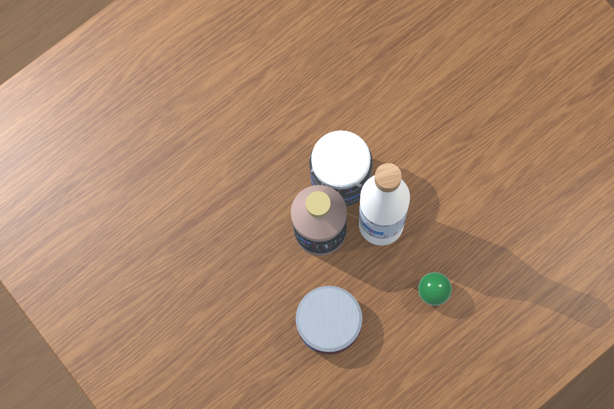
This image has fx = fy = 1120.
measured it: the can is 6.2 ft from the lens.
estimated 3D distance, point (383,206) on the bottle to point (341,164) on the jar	0.5 ft.
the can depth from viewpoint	6.2 ft.
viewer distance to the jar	6.1 ft.
